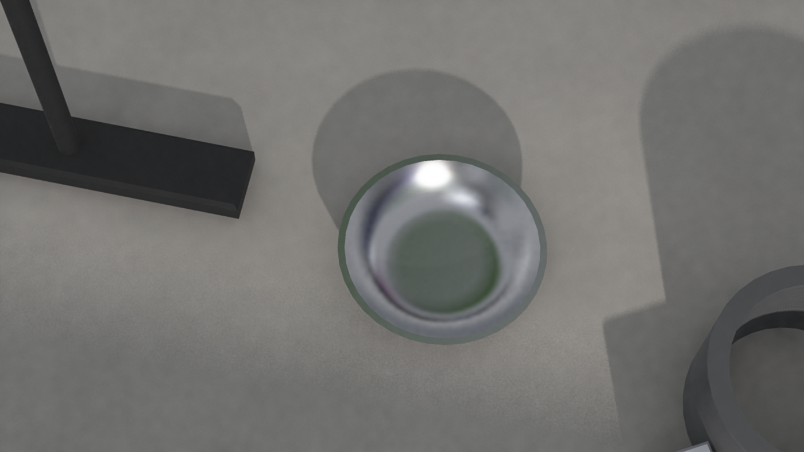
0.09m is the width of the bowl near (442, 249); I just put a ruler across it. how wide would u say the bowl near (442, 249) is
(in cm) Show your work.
Physical span = 9.0 cm (from the question)
Answer: 9.0 cm
